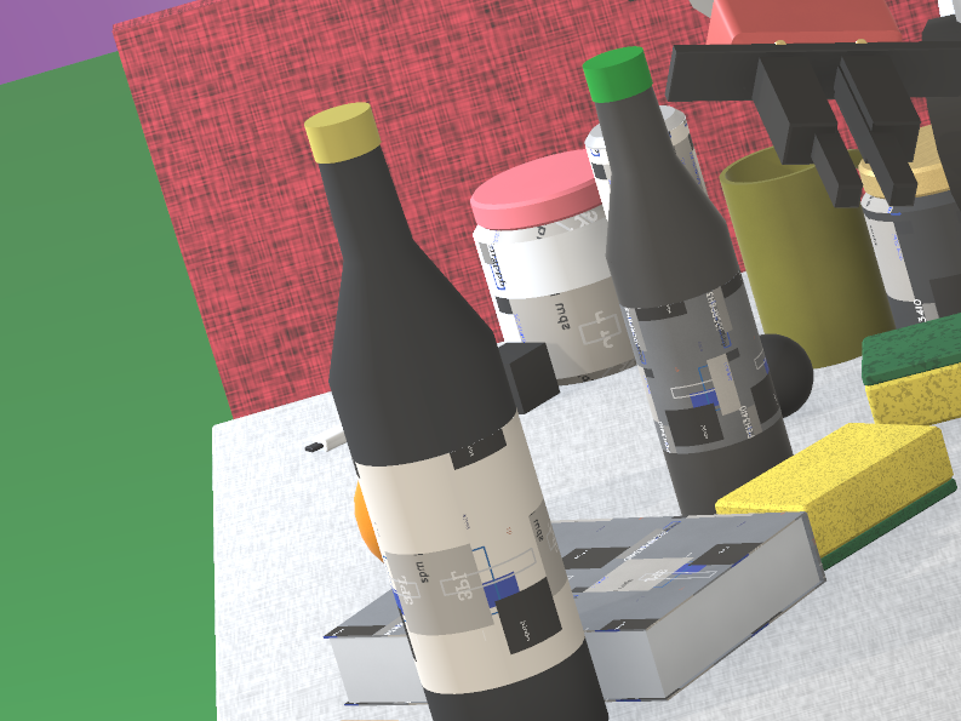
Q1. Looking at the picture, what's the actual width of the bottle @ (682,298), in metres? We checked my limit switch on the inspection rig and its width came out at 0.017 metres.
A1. 0.06

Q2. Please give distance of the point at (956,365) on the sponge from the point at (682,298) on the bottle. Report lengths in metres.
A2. 0.16

